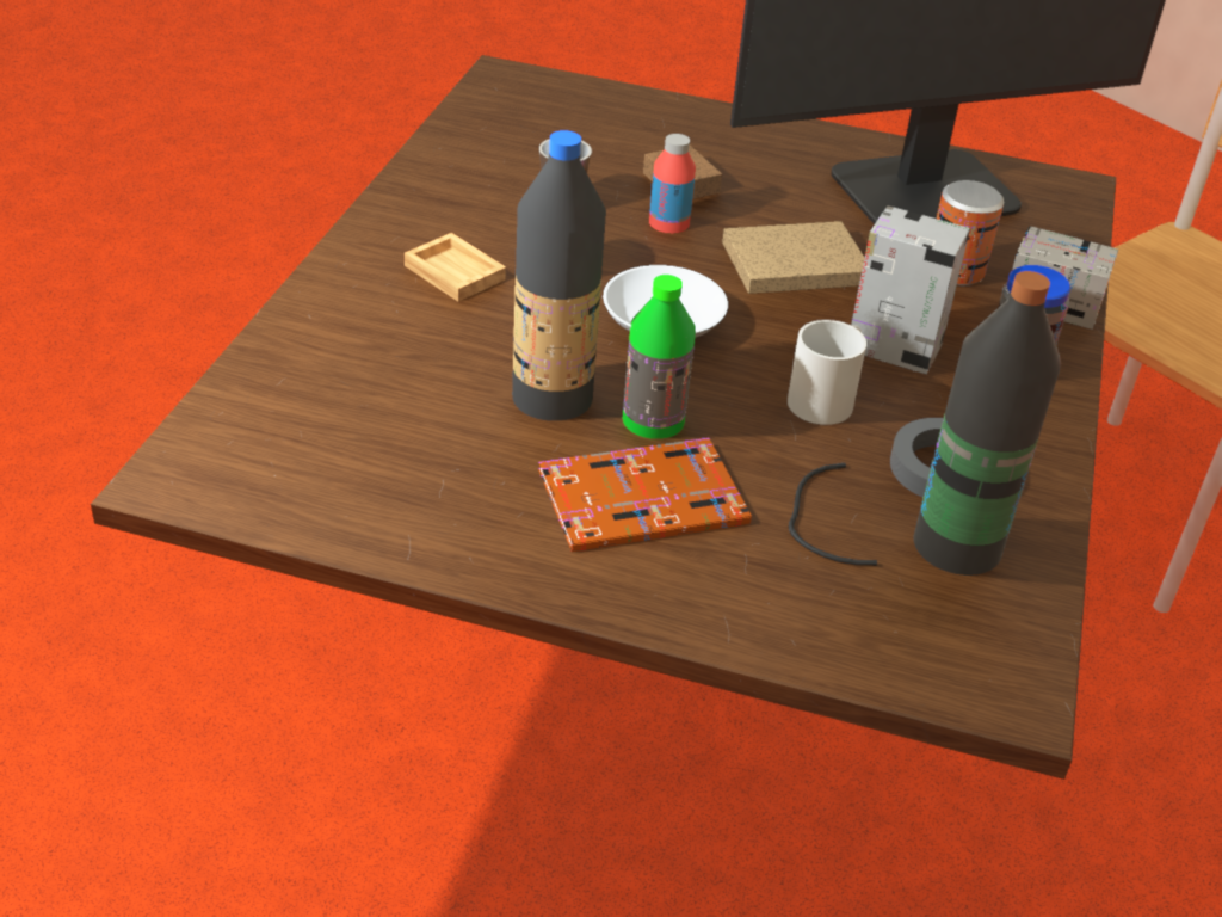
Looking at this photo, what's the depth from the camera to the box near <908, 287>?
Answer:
168 cm
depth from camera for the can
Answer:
182 cm
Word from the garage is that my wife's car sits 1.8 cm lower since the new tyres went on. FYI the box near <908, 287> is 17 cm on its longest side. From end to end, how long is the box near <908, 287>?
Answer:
17 cm
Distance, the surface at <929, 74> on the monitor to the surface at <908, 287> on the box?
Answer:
40 cm
